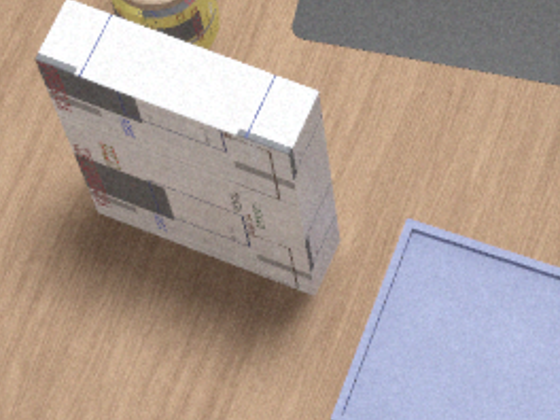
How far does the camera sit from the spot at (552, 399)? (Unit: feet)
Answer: I'd estimate 5.7 ft.
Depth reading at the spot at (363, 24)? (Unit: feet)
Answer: 6.2 ft.
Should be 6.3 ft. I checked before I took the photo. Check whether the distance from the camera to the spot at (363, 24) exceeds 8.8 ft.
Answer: No.
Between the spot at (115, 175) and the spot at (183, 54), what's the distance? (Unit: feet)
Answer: Straight line: 0.7 ft.
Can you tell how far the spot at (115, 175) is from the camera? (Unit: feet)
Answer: The depth is 5.8 ft.
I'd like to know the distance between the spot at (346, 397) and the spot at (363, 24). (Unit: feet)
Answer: It comes to 1.1 ft.
